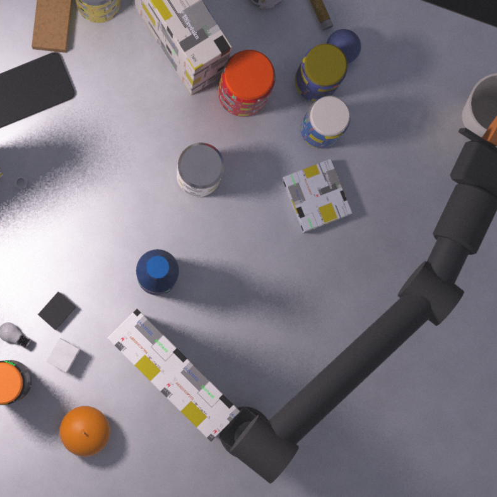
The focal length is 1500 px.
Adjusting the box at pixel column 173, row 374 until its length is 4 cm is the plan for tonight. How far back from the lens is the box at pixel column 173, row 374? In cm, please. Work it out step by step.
Physical size ≈ 18.8 cm
Opposite edges: (122, 323), (225, 426)
Apparent size = √((225 − 122)² + (426 − 323)²) = 146 px
Distance from the camera = focal length × physical size ÷ apparent size = 1500 × 18.8 ÷ 146 = 193.2 cm
